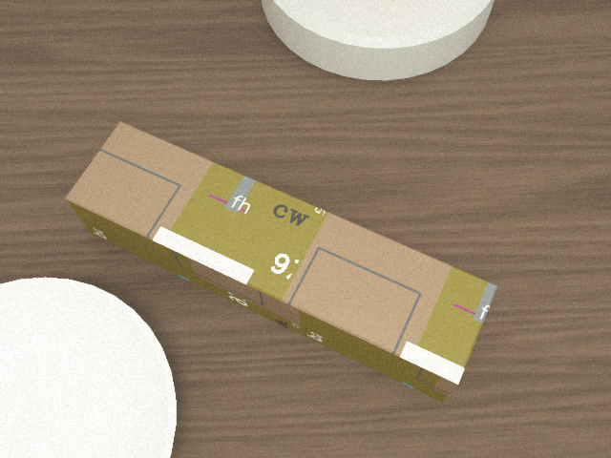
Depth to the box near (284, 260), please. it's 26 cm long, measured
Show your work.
Actual span = 26.0 cm (your figure)
Edge pixels: (82, 174), (473, 345)
Apparent span = √((473 − 82)² + (345 − 174)²) = 427 px
Focal length ≈ 680 px
Depth = focal length × actual span ÷ apparent span = 680 × 26.0 ÷ 427 = 41.4 cm
